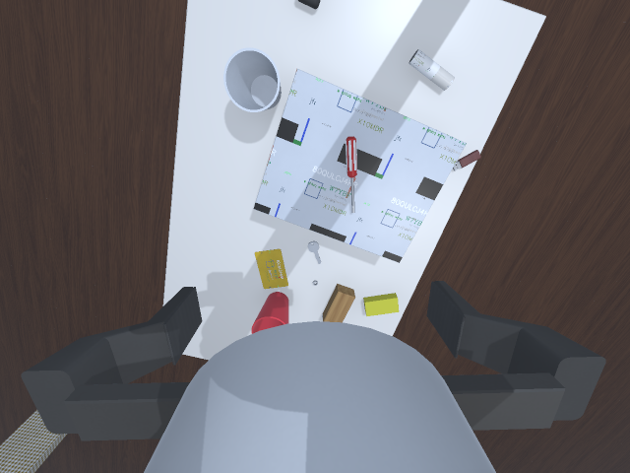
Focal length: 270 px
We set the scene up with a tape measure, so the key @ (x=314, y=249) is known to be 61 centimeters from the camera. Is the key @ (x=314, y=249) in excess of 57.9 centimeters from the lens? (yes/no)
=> yes
